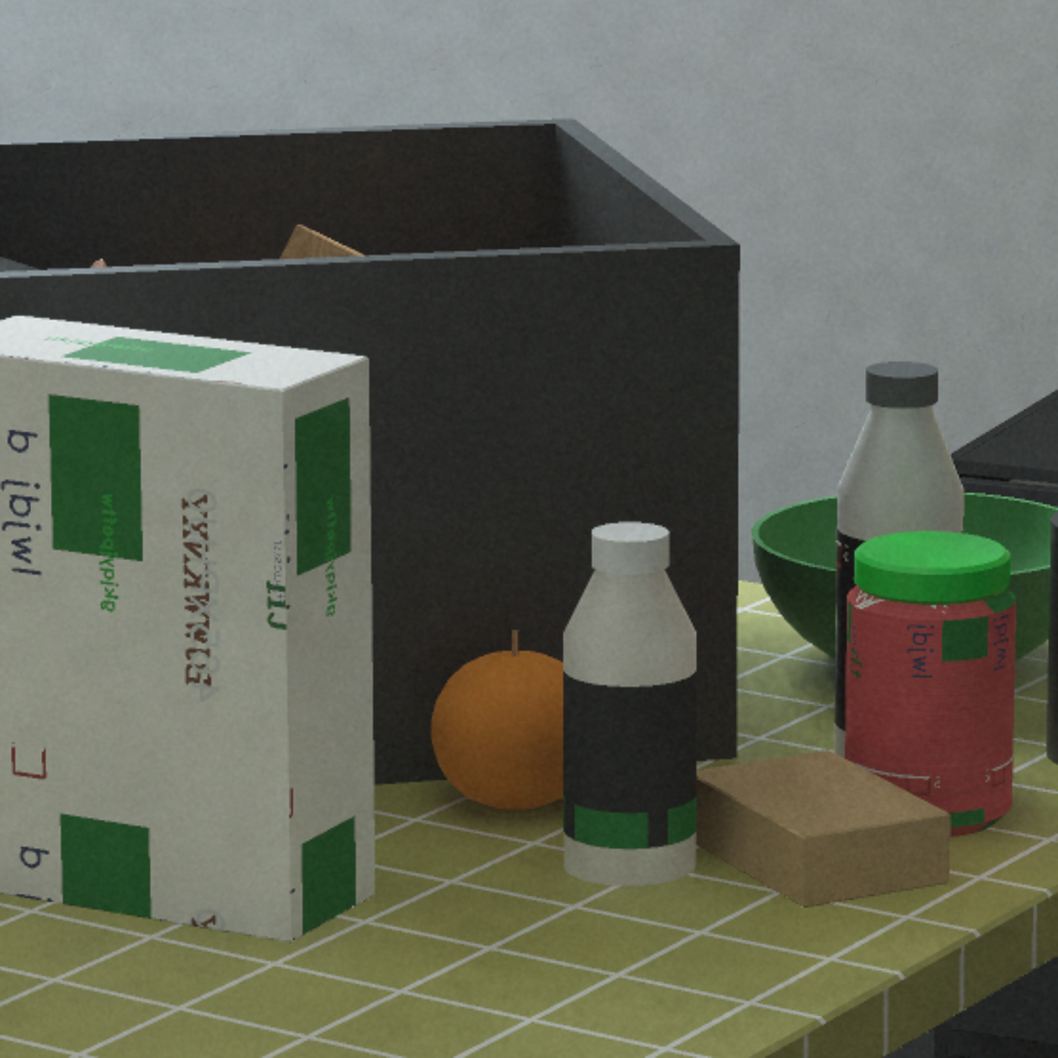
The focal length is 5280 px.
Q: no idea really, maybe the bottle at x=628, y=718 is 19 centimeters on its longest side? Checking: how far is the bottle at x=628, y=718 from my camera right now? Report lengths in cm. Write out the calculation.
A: True size ≈ 14.1 cm
Edges: (629, 524), (629, 885)
Size in pixels = 885 - 524 = 361 px
Distance = focal length × true size / size in pixels = 5280 × 14.1 / 361 = 206.2 cm
